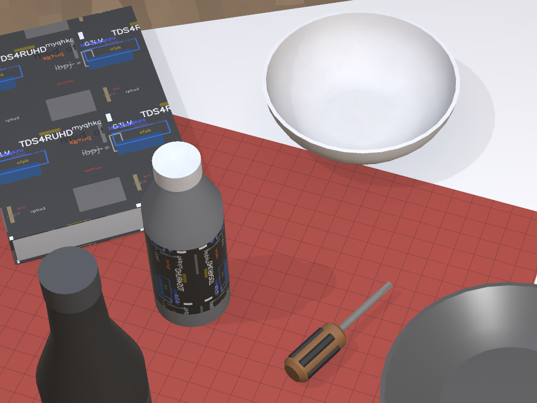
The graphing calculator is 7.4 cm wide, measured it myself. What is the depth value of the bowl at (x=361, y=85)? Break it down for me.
True size ~ 14.5 cm
Edges: (262, 87), (459, 87)
Apparent size = 459 - 262 = 197 px
Focal length ~ 1480 px
Distance from the camera = focal length * true size / apparent size = 1480 * 14.5 / 197 = 108.9 cm
